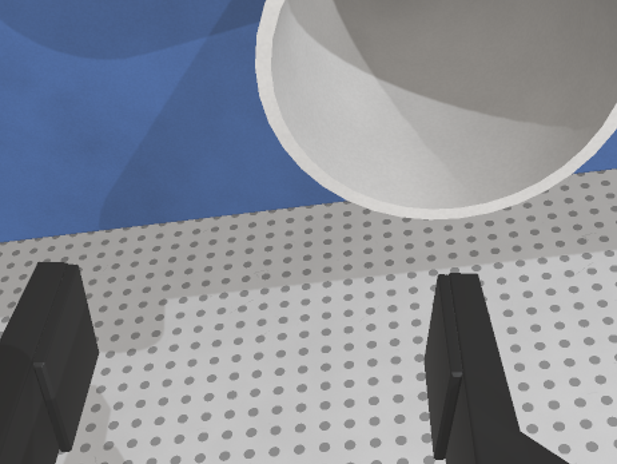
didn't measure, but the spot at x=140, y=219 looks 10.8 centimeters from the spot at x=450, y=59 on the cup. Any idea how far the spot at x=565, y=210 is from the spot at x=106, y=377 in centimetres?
35.5cm
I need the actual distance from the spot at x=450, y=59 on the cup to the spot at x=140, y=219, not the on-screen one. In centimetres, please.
15cm
